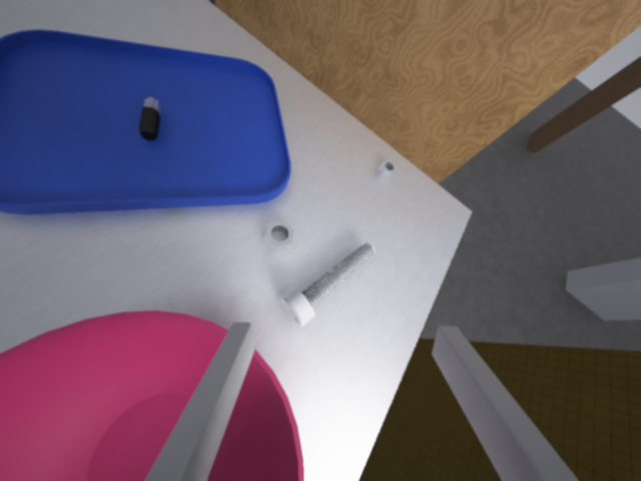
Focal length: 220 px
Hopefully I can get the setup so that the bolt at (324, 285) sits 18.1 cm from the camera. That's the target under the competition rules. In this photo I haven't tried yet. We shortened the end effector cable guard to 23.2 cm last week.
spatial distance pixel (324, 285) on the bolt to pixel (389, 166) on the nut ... 19.5 cm
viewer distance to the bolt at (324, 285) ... 20 cm
